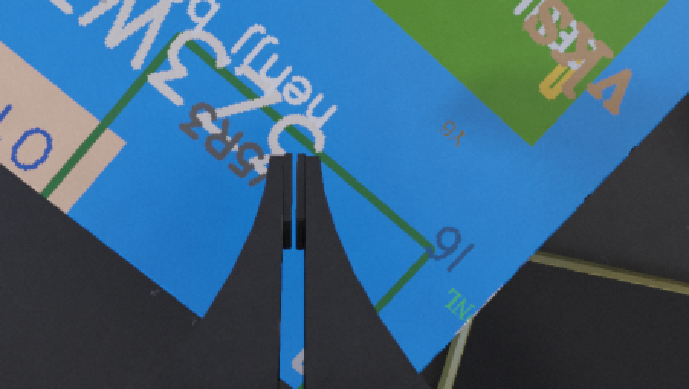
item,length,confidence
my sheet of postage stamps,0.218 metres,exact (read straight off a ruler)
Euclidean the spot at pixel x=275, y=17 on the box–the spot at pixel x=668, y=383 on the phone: 0.187 metres
